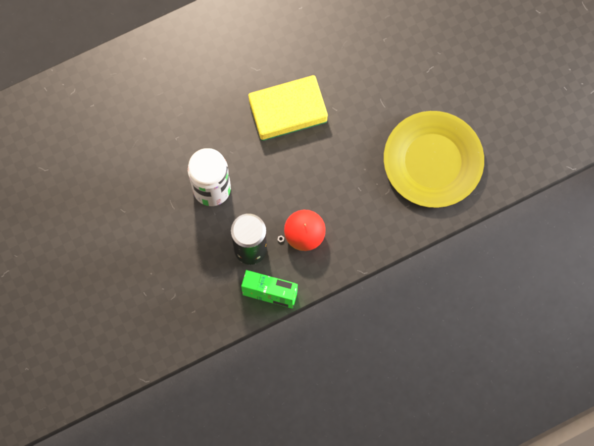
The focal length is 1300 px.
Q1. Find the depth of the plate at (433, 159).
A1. 2.15m.

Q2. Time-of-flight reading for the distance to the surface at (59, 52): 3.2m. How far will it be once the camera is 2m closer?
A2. 1.2m.

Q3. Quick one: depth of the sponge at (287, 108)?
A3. 2.14m.

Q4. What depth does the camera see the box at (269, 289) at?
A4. 2.03m.

